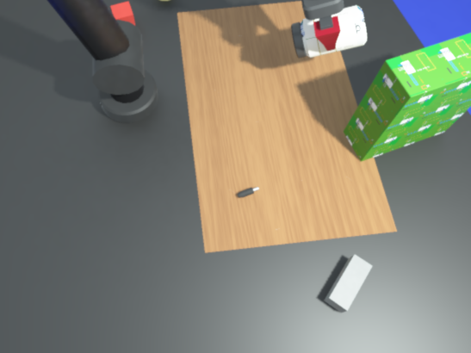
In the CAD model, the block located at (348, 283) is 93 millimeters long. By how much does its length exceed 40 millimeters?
53 millimeters.
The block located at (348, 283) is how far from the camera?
733 millimeters.
